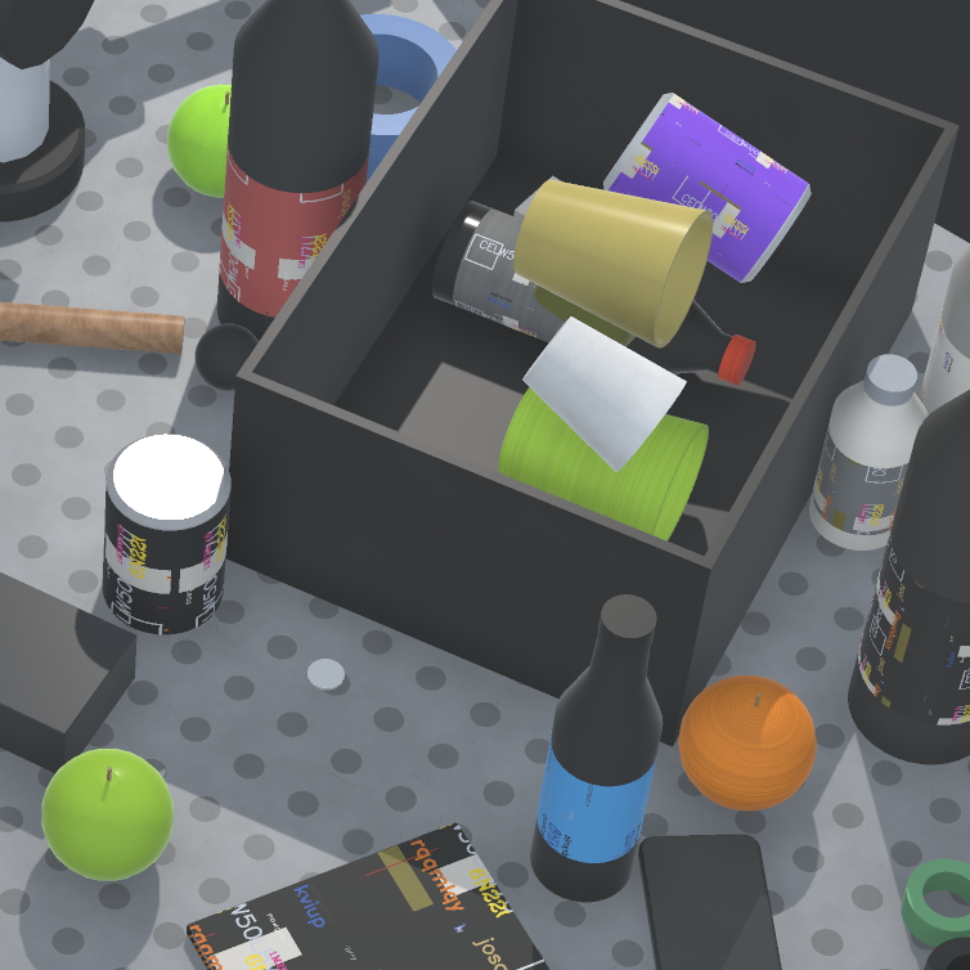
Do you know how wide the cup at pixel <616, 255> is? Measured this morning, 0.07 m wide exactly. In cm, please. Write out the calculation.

Physical size: about 7.0 cm (as stated)
There's nothing to calculate: the width is 7.0 cm.
